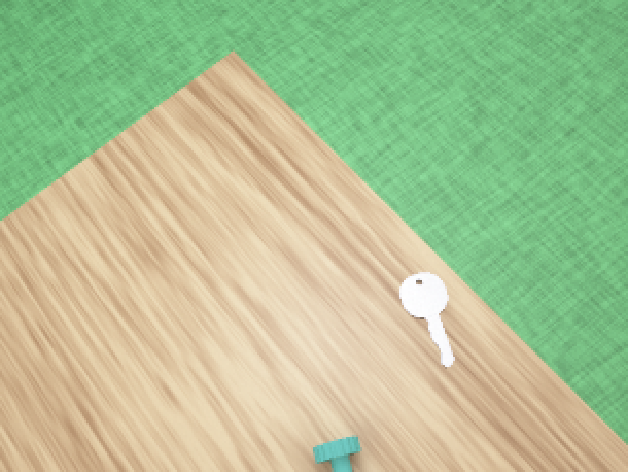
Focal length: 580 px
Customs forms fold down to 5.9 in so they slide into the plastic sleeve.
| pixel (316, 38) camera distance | 16 in |
